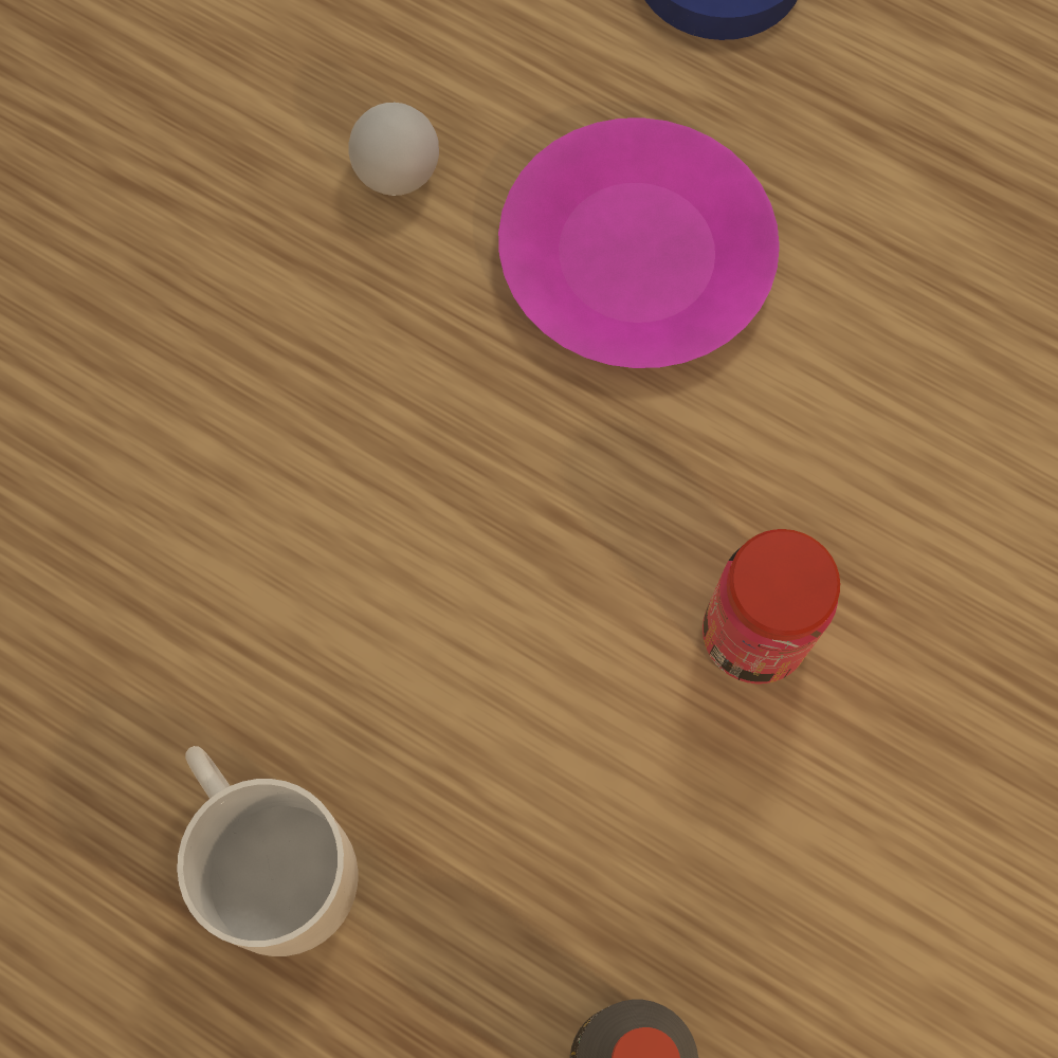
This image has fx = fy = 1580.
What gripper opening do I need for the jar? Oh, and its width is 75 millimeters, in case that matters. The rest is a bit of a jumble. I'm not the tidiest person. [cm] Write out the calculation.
Physical span = 7.5 cm (your figure)
No estimate is needed, so the answer is 7.5 cm.
